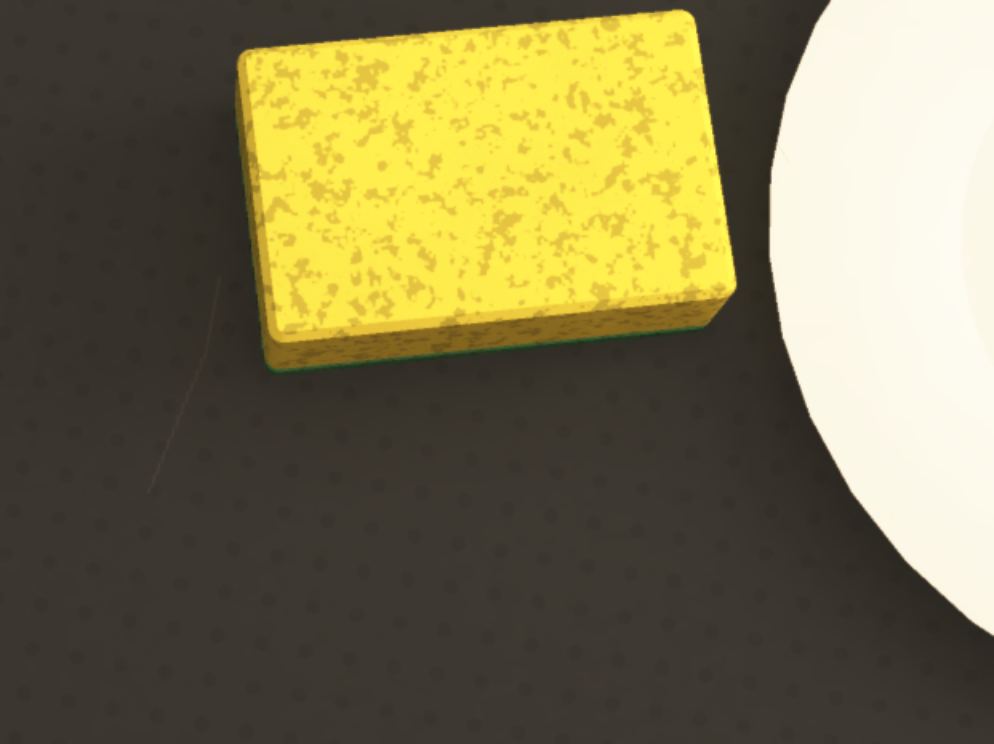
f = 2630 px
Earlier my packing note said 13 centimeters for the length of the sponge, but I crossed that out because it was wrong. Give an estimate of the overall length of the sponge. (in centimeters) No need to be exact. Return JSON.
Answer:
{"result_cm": 11}
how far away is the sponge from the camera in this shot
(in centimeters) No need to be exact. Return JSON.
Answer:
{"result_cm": 62}
